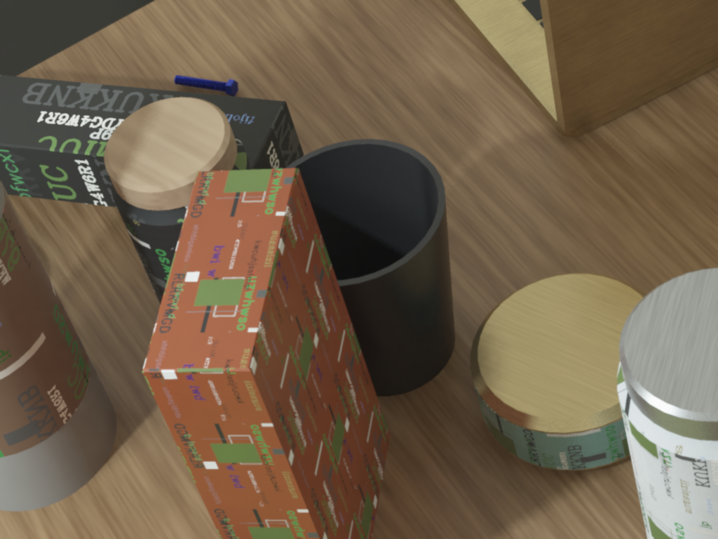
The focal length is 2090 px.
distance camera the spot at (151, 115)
approx. 89.1 centimetres
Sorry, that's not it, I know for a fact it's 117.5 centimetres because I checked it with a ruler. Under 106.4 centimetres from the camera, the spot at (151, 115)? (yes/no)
no
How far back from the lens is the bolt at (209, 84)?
approx. 141.4 centimetres
